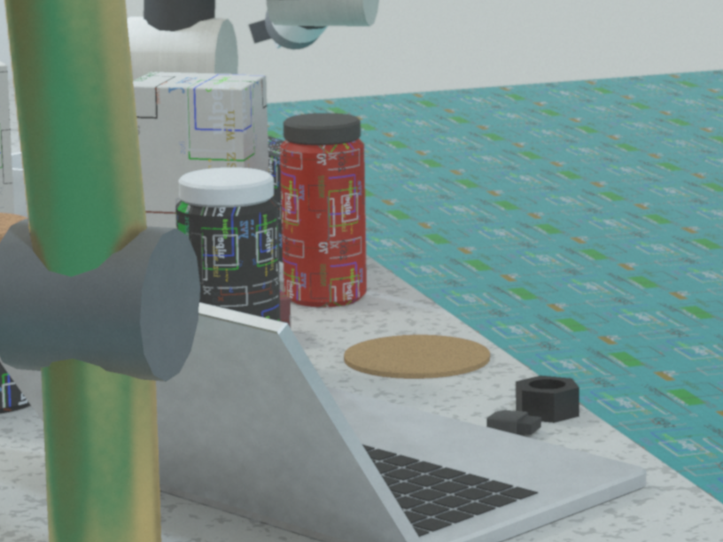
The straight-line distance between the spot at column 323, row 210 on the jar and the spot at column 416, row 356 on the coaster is 0.2 meters.
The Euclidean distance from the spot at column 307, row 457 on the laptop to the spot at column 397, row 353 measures 0.5 meters.
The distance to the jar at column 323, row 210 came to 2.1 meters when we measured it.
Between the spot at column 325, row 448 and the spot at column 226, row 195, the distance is 0.4 meters.
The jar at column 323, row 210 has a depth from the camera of 2.1 meters.
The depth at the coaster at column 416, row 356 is 2 meters.
